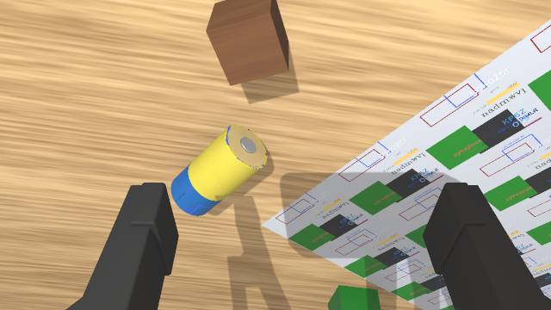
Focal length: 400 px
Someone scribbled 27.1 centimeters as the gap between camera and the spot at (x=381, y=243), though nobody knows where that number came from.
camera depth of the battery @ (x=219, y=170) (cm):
18.9
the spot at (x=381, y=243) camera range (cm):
26.9
